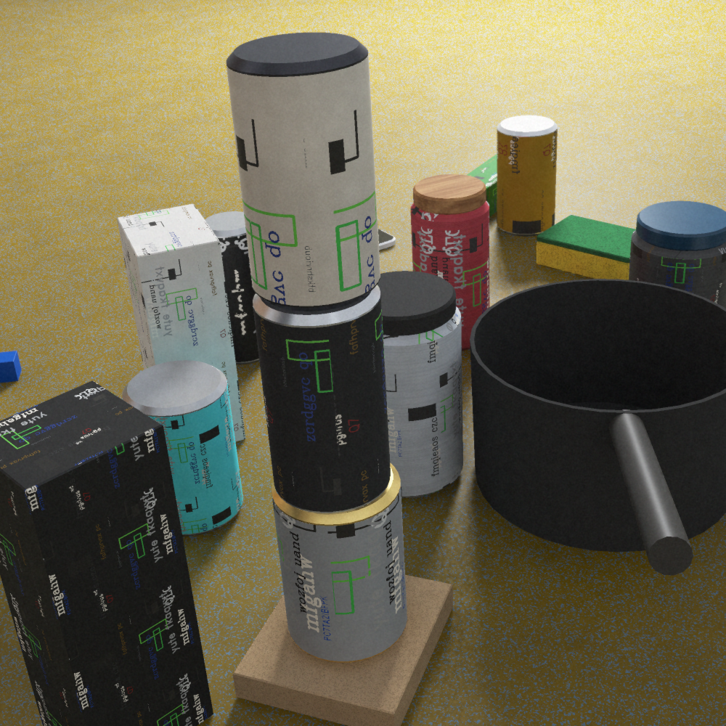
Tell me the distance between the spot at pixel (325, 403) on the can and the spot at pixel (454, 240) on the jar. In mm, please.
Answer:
429 mm.
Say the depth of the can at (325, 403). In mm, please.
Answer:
557 mm.
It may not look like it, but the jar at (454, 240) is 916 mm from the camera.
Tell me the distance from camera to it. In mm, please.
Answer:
916 mm.
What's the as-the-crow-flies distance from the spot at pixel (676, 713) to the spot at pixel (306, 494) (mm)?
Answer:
241 mm.
